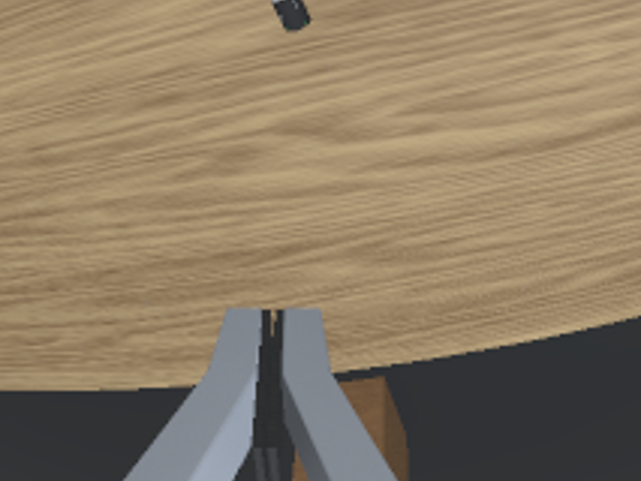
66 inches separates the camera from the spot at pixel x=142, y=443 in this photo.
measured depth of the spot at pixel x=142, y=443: 66 inches
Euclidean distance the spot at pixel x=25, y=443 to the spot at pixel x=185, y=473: 78 inches
